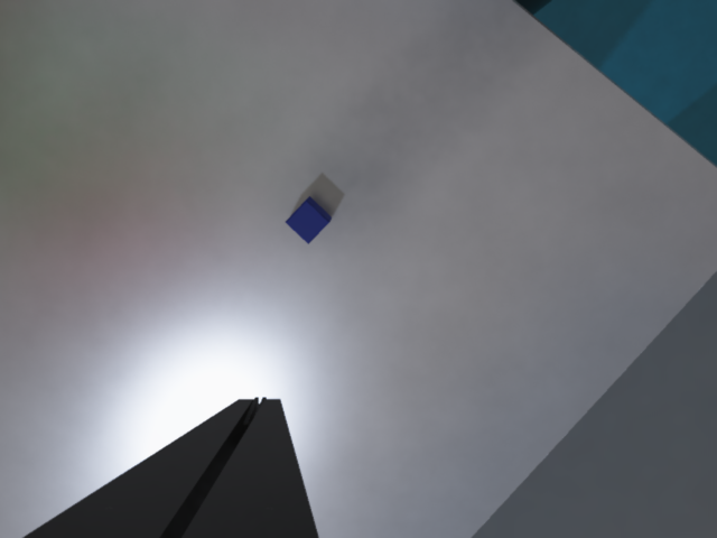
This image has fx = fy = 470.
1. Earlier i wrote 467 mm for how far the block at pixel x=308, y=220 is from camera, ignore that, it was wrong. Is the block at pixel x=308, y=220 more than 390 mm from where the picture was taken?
no
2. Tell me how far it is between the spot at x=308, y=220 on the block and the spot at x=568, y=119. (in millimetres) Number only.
199
